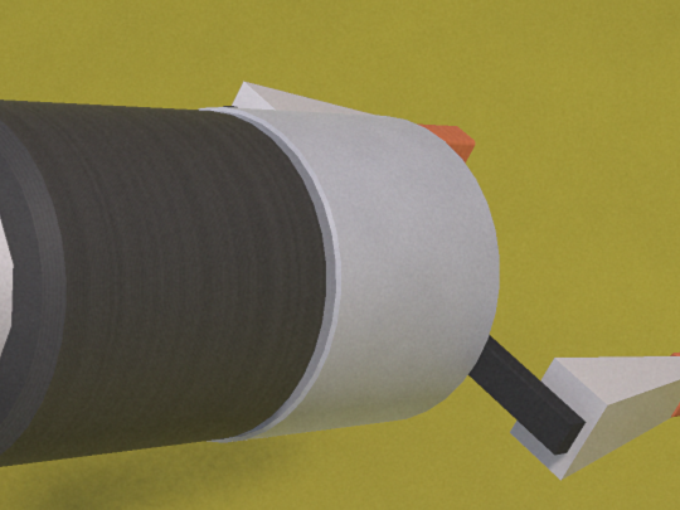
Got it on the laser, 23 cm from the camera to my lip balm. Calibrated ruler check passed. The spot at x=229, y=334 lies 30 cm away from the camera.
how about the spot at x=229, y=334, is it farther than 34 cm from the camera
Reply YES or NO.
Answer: NO
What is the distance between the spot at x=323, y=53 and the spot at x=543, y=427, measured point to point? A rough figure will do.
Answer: 35 cm
